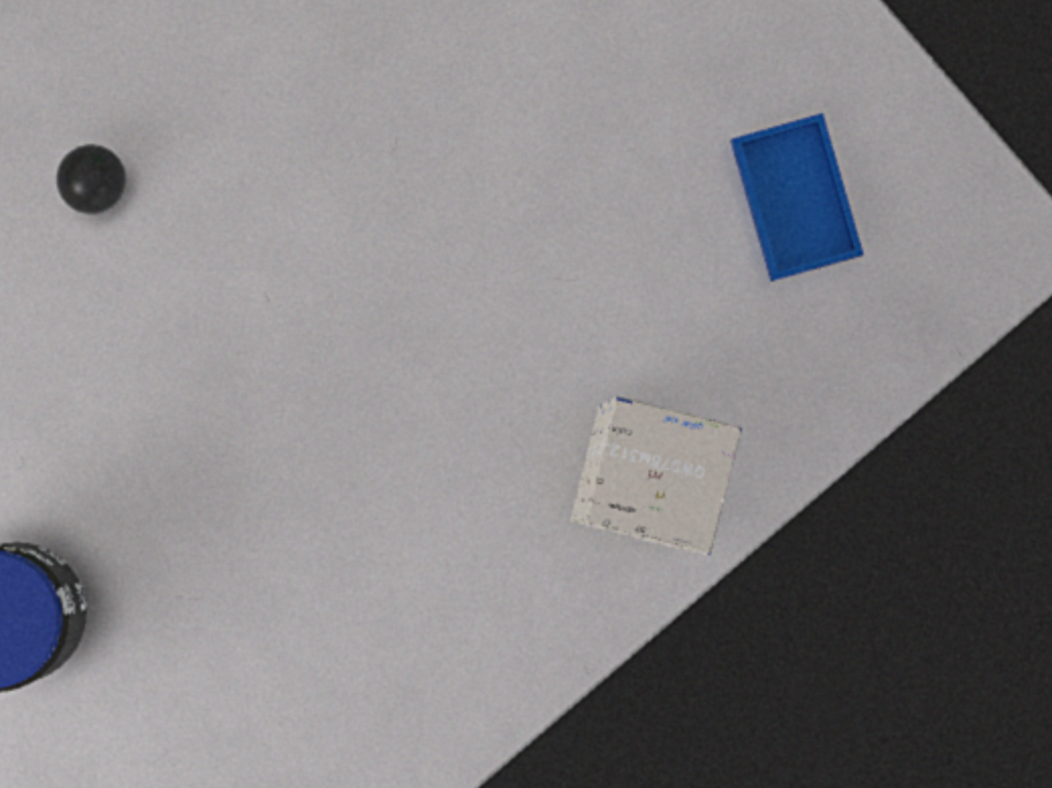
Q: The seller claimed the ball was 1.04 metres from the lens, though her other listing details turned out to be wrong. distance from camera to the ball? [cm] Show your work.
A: True size ≈ 4.1 cm
Edge pixels: (57, 179), (126, 179)
Size in the image = 126 − 57 = 69 px
Focal length ≈ 3500 px
Distance from the camera = focal length × true size ÷ size in the image = 3500 × 4.1 ÷ 69 = 208.0 cm
